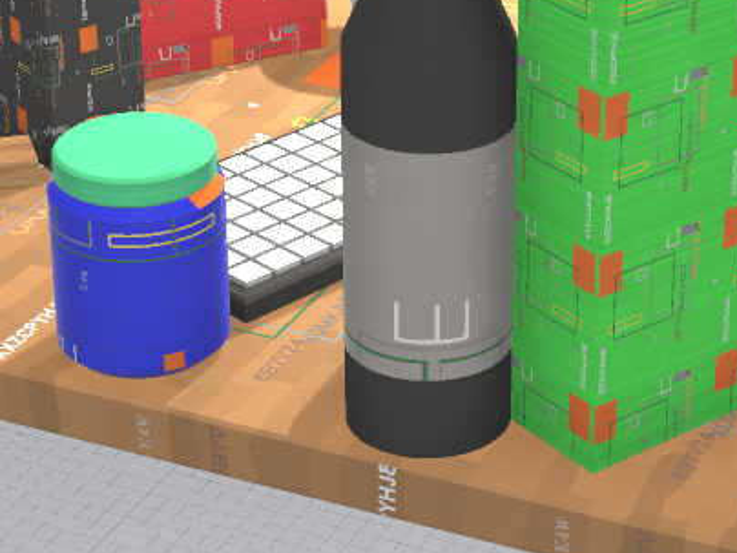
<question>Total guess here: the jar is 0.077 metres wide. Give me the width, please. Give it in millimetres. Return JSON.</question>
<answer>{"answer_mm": 80}</answer>
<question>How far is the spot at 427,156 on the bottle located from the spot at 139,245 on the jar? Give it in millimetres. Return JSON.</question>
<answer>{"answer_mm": 164}</answer>
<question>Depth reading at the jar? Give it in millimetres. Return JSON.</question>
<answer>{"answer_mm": 1125}</answer>
